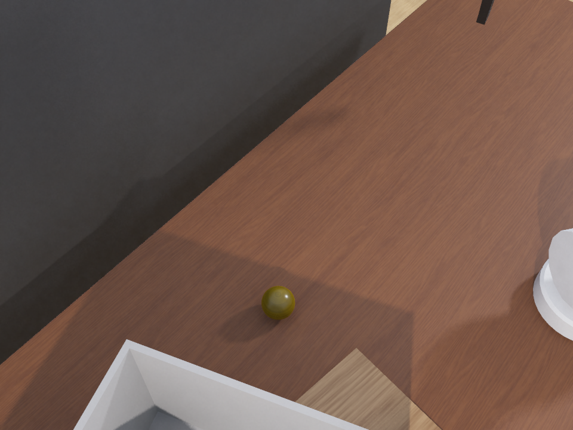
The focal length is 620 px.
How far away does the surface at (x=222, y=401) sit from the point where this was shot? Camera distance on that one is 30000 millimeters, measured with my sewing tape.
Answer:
About 605 millimeters, going by the photo. Is 30000 millimeters a typo?
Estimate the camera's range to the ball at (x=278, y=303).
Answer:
768 millimeters
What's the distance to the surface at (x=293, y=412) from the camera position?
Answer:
558 millimeters
